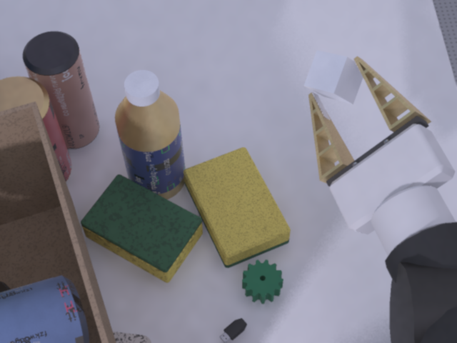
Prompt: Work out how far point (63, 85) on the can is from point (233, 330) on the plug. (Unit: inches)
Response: about 11 inches

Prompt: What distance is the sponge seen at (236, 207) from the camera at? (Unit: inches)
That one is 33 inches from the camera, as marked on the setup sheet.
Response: 33 inches

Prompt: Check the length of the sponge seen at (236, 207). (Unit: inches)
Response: about 4.7 inches

